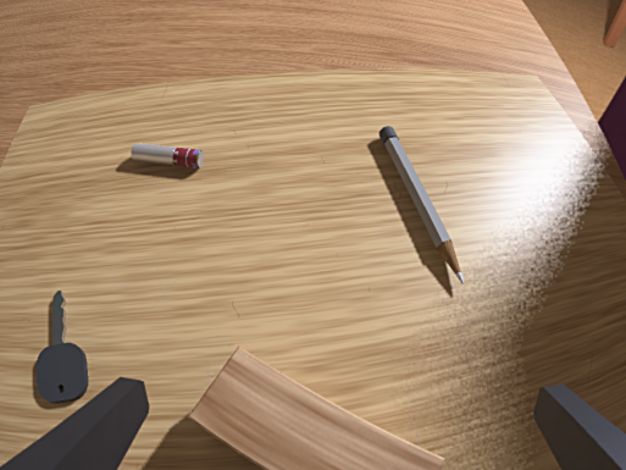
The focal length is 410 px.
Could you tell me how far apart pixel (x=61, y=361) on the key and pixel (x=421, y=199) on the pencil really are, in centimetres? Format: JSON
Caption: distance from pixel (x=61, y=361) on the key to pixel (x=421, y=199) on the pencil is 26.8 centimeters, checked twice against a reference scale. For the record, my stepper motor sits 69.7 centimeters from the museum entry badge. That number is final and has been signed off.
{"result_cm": 26.8}
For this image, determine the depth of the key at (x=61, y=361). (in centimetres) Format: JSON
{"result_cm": 21.6}
